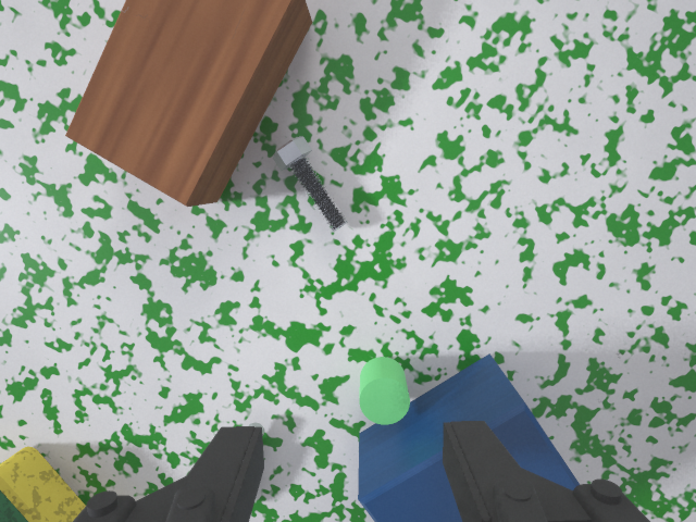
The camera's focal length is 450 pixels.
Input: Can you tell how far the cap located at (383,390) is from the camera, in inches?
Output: 5.1
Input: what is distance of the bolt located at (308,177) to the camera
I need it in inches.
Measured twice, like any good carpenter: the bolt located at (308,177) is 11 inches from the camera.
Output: 11
